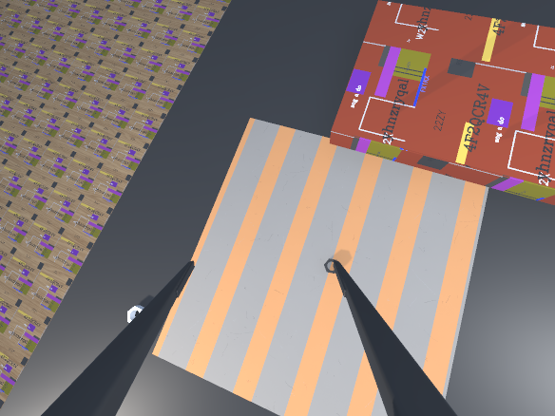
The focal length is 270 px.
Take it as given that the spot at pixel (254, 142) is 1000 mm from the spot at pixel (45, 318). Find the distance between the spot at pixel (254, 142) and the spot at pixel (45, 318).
1000 mm.
